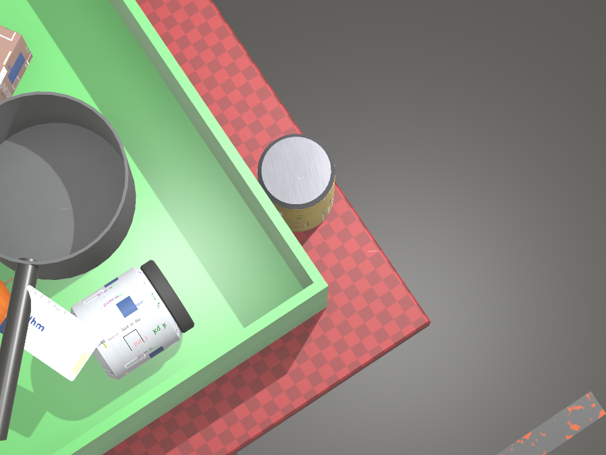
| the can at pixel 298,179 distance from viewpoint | 5.1 feet |
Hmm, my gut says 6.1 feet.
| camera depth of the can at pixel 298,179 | 5.1 feet |
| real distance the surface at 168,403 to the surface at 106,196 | 0.7 feet |
